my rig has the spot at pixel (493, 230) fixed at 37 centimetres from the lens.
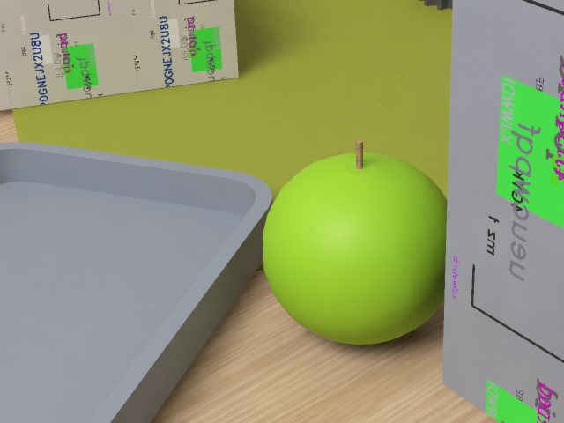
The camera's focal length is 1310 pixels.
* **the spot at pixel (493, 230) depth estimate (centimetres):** 37
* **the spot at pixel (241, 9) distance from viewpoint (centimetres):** 70
